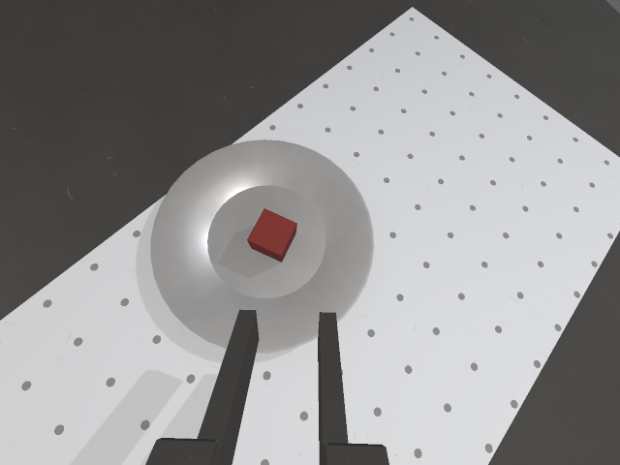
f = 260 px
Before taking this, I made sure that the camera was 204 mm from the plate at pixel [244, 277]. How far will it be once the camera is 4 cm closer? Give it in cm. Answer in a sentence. That would be 16.4 cm.
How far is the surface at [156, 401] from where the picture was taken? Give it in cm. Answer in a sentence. The depth of the surface at [156, 401] is 17.9 cm.
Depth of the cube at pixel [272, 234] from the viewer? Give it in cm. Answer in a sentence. In camera coordinates, the cube at pixel [272, 234] has a depth of 18.8 cm.
